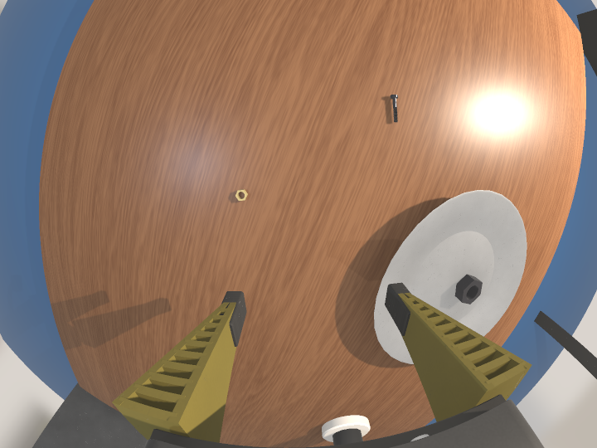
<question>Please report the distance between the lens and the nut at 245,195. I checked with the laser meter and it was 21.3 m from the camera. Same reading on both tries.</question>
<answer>About 21.3cm, going by the photo. Is 21.3 m a typo?</answer>
